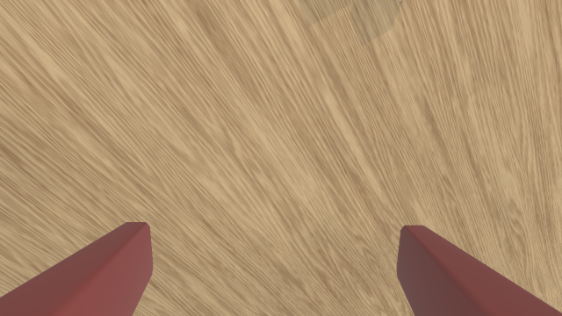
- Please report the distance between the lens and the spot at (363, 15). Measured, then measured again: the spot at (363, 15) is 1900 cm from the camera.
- It looks closer to 31.3 cm, so I'd double-check that 1900 cm.
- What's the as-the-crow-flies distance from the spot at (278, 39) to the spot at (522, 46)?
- 24.8 cm
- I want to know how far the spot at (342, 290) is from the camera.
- 46.2 cm
